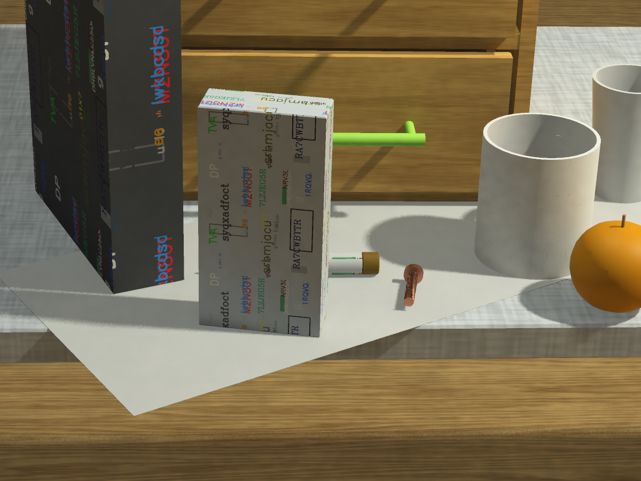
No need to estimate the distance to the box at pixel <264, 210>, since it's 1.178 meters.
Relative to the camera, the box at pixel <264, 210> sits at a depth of 1.178 meters.
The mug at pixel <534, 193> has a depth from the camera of 1.273 meters.
